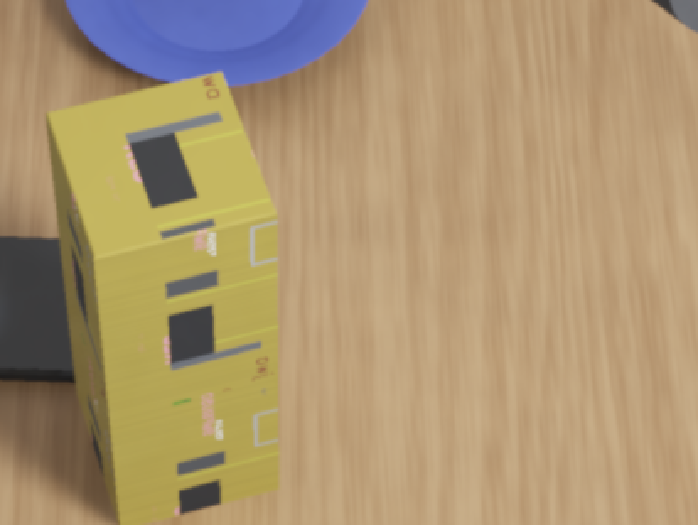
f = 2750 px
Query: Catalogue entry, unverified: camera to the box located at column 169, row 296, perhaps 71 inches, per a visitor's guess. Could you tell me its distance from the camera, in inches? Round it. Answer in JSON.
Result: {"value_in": 41}
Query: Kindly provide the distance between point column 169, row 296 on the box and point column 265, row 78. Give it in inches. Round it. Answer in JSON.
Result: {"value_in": 11}
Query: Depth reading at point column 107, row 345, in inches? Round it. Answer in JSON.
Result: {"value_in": 41}
